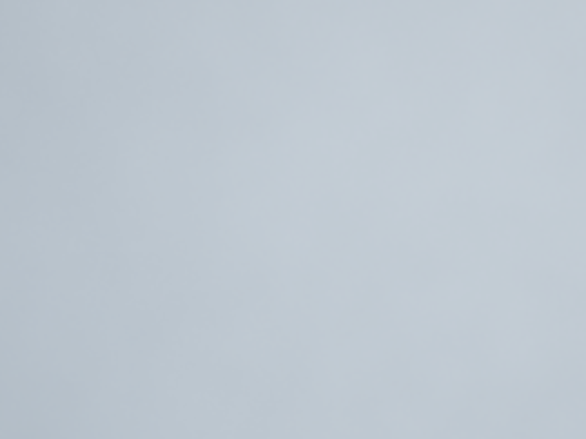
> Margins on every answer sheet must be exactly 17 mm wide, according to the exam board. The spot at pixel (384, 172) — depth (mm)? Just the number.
181
